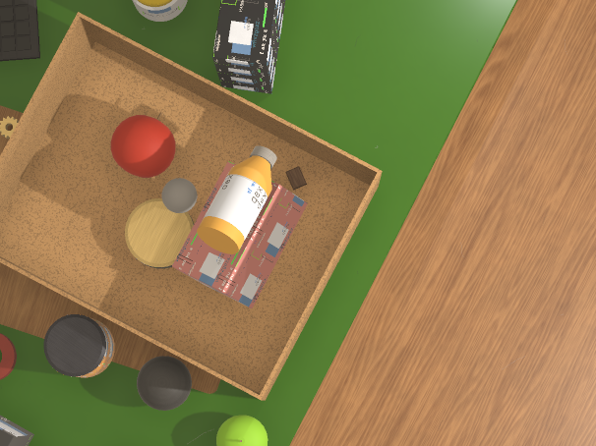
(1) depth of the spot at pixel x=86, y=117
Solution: 8.5 feet
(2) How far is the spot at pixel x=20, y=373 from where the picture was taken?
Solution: 8.4 feet
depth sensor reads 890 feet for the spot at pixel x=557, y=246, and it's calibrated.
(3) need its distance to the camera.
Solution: 890 feet can't be right. It looks like about 10.6 feet.
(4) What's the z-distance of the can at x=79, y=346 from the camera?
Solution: 8 feet
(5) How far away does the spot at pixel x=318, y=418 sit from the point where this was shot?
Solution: 10.5 feet
